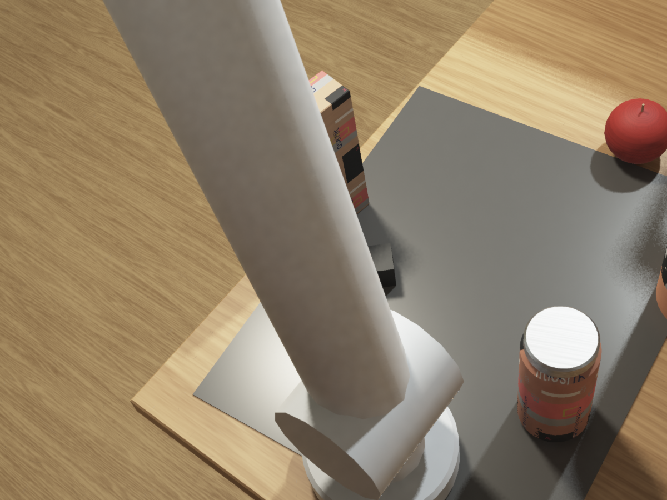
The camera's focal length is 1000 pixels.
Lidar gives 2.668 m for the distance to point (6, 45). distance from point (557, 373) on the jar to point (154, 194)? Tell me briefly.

1.585 m

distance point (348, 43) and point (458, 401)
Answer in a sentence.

I get 1.62 m.

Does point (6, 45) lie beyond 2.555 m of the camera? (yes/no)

Yes

